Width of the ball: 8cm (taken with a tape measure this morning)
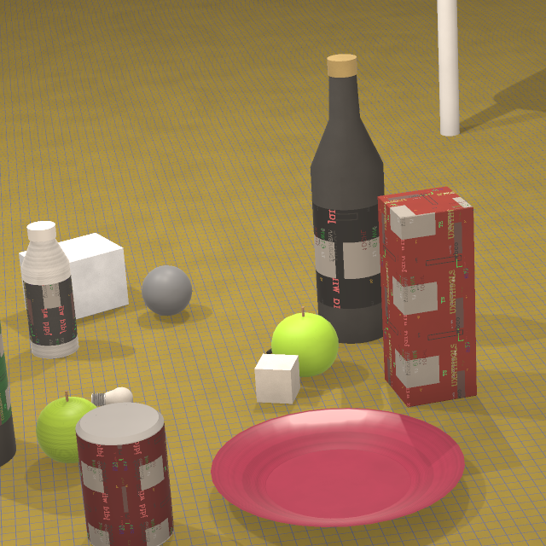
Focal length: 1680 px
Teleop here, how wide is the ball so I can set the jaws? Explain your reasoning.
Real size = 8.0 cm (as stated)
So the width is 8.0 cm.
